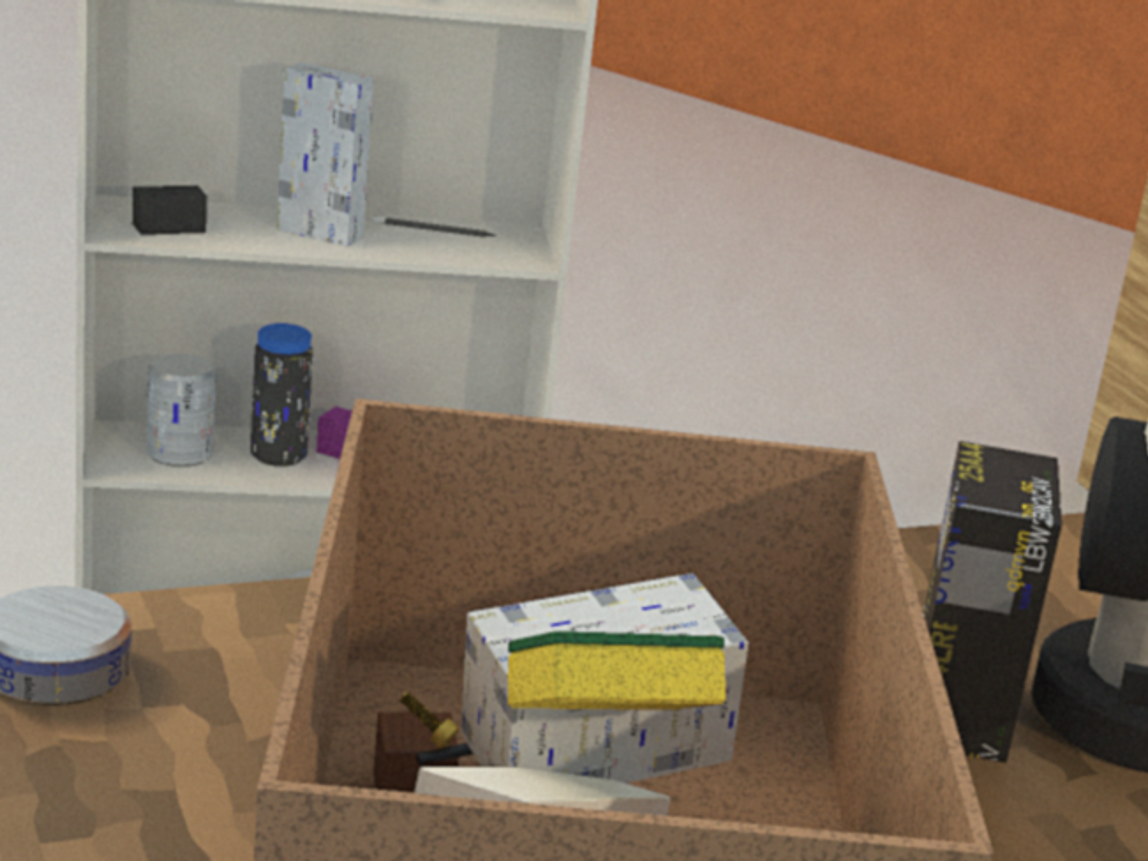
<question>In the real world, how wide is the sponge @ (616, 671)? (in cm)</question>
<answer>That'd be about 3.5 cm.</answer>
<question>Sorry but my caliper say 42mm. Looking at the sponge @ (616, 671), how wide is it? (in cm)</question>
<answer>4.2 cm wide.</answer>
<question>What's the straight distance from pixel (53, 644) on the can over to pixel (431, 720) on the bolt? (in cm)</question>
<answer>28.3 cm</answer>
